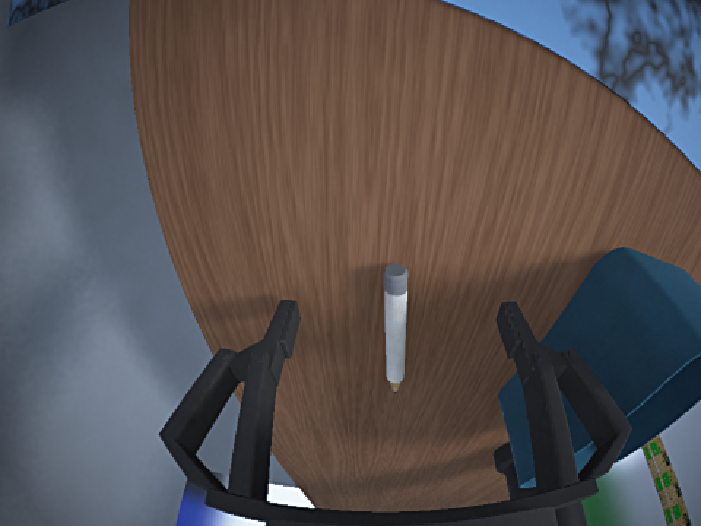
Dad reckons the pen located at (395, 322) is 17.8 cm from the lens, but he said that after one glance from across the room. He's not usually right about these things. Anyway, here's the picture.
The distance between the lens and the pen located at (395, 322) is 13.2 cm.
